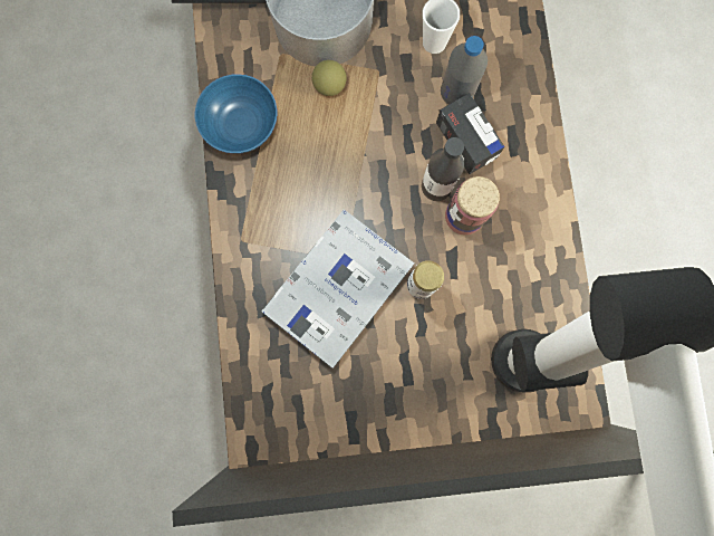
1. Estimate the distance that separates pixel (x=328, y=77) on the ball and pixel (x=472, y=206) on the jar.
About 373 mm.
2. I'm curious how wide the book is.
I'd put it at 165 mm.
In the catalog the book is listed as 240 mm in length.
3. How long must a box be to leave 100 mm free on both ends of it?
It works out to 440 mm.
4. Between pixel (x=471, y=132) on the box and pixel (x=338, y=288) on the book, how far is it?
375 mm
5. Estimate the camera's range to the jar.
That's 1068 mm.
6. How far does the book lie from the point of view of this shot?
That's 1179 mm.
